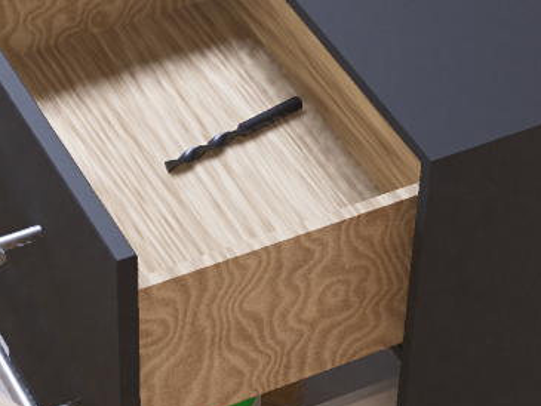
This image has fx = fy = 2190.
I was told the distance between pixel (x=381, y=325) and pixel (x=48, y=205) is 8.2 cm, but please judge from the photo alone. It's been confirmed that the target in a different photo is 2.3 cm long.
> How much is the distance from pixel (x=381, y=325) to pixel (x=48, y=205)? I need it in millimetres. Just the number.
204
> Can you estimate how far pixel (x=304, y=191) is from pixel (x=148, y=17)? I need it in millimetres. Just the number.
198
